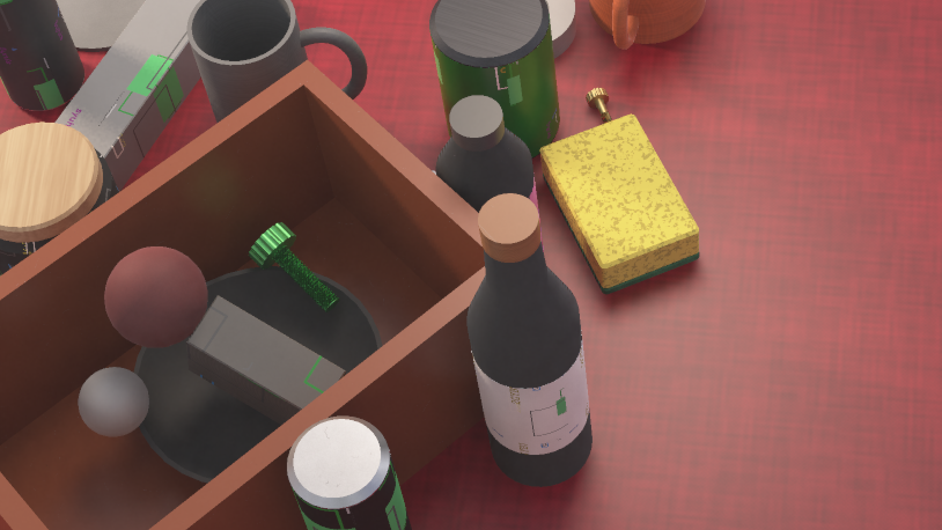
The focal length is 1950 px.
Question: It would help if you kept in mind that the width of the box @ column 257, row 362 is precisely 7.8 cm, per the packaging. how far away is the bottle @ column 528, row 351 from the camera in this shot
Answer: 101.8 cm

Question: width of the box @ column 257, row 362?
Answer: 7.8 cm

